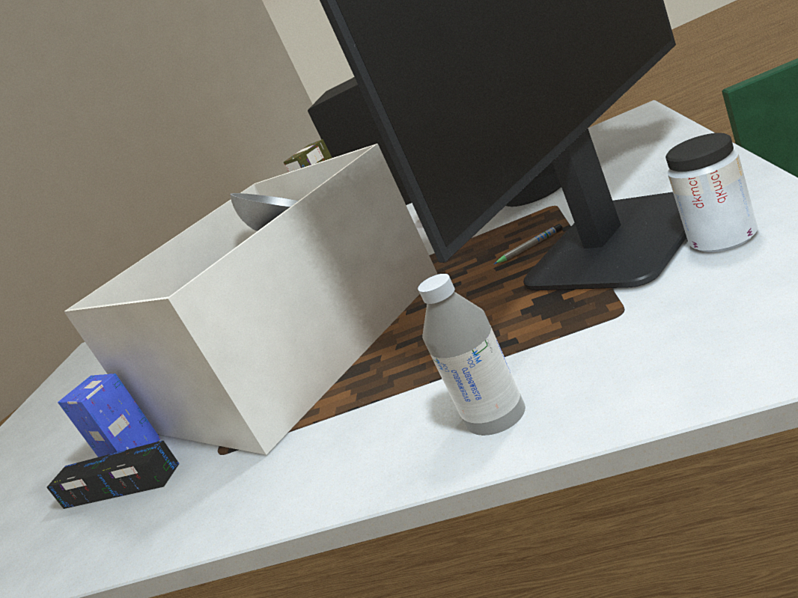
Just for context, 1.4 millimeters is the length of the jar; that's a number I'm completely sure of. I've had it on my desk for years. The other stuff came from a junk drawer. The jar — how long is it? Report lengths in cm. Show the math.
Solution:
1.4 millimeters can't be right, so I'll go by the picture.
Distance ≈ 69.9 cm
Edges: (696, 137), (725, 250)
Size in the image = √((725 - 696)² + (250 - 137)²) = 117 px
Focal length ≈ 660 px
Actual size = distance · size in the image / focal length = 69.9 · 117 / 660 = 12.4 cm
